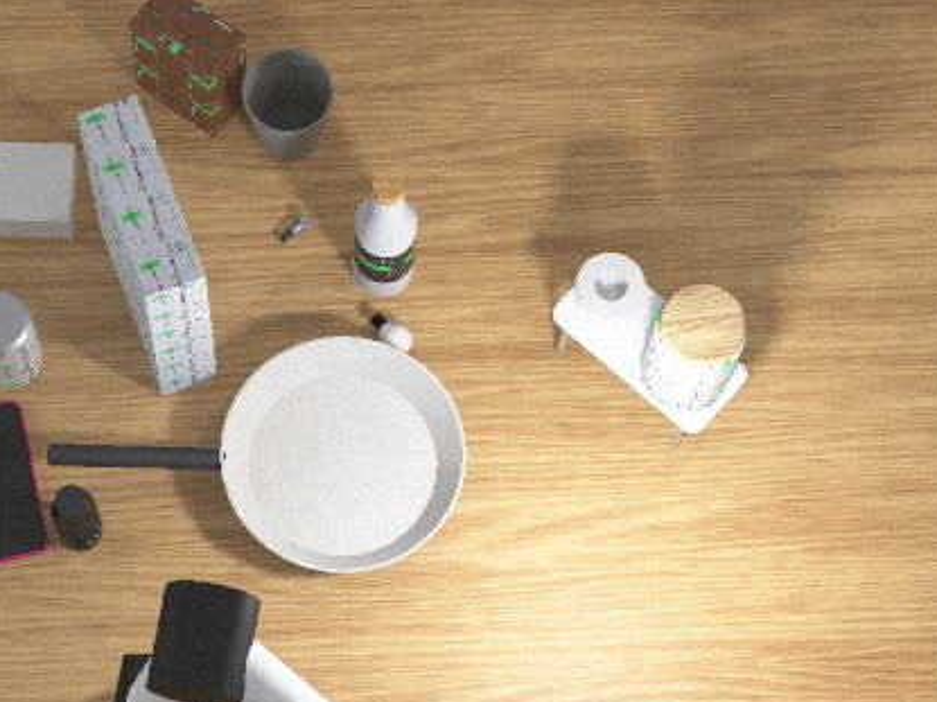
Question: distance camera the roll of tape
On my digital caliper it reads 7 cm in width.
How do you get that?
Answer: Physical span = 7.0 cm (as stated)
Edge pixels: (577, 277), (641, 299)
Apparent span = √((641 - 577)² + (299 - 277)²) = 68 px
Focal length ≈ 2870 px
Depth = focal length × physical span / apparent span = 2870 × 7.0 / 68 = 295.4 cm
